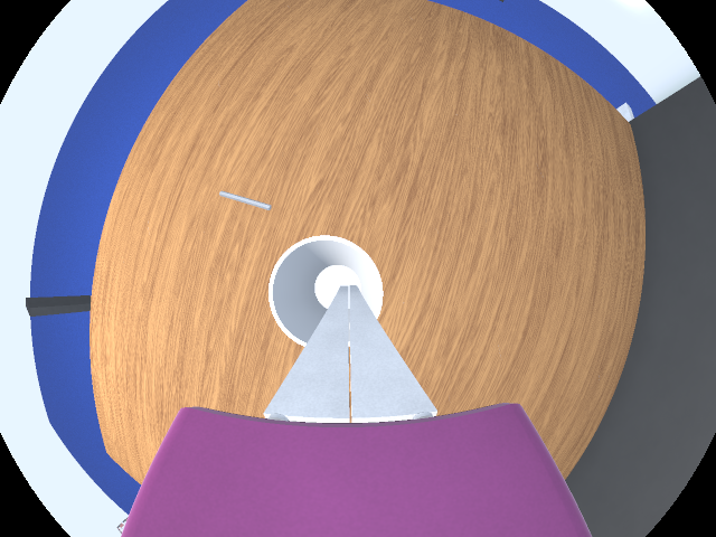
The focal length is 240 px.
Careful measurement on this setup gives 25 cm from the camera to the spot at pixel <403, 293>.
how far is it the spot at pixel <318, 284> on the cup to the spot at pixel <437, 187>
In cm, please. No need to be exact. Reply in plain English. Straight-line distance, the spot at pixel <318, 284> on the cup to the spot at pixel <437, 187>: 17 cm.
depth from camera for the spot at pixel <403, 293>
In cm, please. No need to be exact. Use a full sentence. The spot at pixel <403, 293> is at a depth of 25 cm.
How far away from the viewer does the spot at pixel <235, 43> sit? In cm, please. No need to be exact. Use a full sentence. The depth of the spot at pixel <235, 43> is 27 cm.
